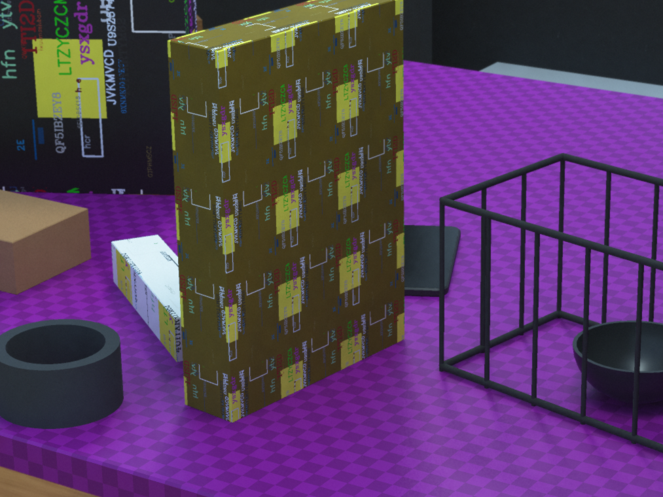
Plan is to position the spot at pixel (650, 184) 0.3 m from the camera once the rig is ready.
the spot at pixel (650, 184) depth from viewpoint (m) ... 2
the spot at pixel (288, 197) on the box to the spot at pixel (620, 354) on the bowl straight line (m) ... 0.3
